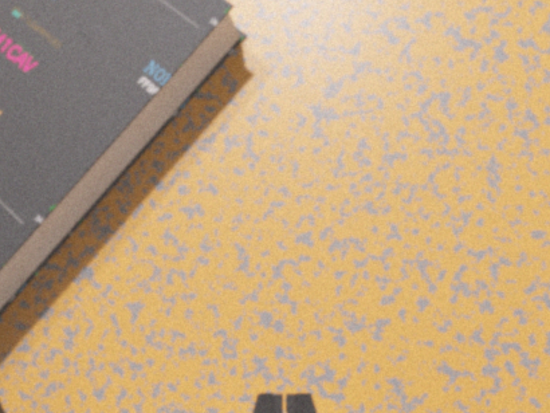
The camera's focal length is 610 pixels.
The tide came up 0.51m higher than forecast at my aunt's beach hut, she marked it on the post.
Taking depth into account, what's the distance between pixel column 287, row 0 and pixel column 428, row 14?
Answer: Around 0.053m, point to point.
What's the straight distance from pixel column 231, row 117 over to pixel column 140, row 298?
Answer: Straight line: 0.074m.
